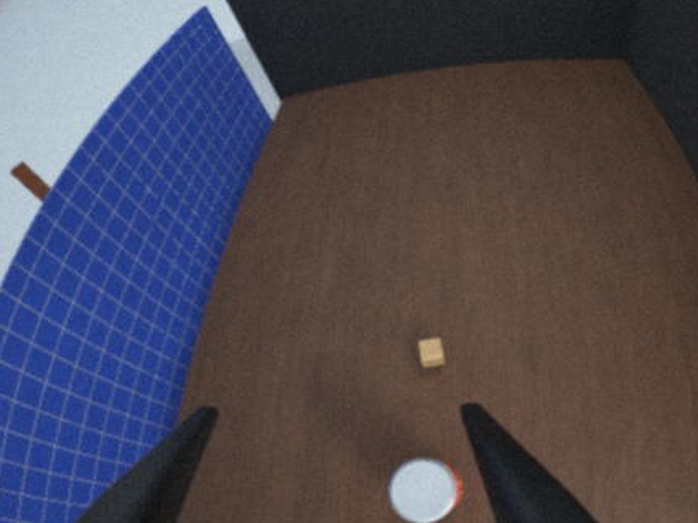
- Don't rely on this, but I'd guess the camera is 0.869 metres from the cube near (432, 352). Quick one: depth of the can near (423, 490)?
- 0.316 metres.
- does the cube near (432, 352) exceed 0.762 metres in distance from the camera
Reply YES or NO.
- NO.
